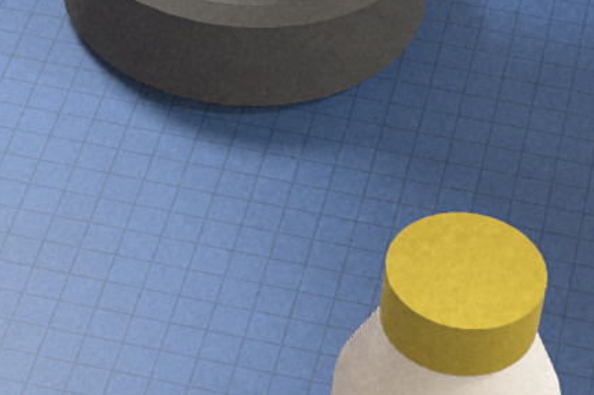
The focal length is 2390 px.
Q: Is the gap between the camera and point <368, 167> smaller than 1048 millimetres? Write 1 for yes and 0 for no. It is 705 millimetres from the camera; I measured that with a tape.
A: 1.
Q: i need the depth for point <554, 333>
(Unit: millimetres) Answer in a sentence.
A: The camera depth at point <554, 333> is 662 millimetres.
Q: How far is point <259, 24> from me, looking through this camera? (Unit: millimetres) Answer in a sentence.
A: Point <259, 24> is at a depth of 693 millimetres.
